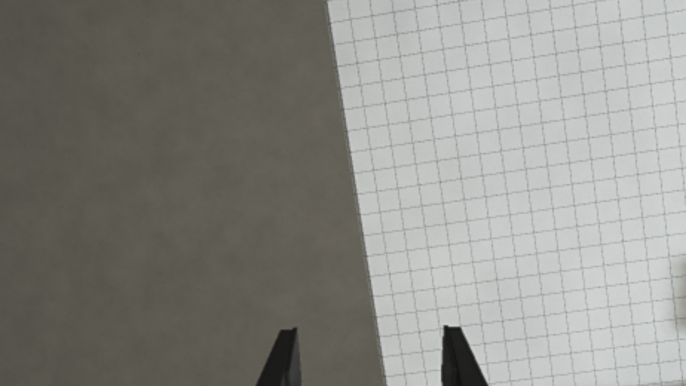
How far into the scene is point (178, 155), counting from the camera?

Around 1104 millimeters.

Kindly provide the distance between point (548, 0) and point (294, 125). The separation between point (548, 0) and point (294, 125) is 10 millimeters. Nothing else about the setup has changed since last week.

I think there's been a mix-up: it looks like 832 millimeters, not 10 millimeters.

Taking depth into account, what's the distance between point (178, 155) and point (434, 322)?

908 millimeters

